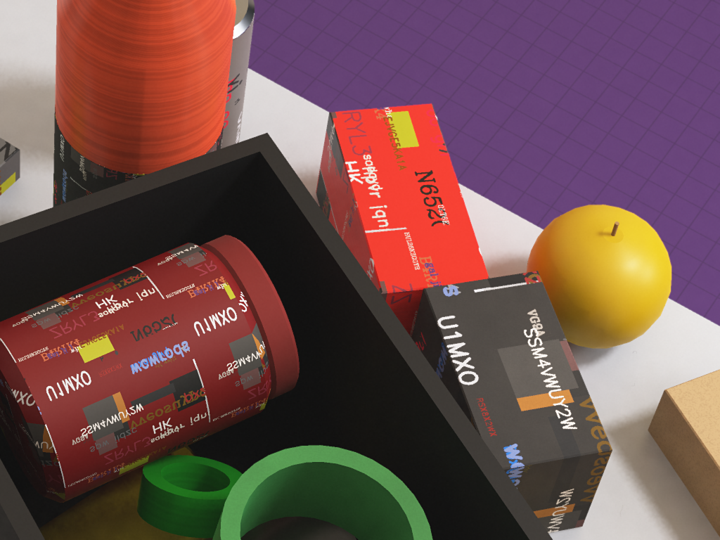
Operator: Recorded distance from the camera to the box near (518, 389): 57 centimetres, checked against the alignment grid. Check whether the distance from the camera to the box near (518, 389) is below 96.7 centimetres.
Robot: Yes.
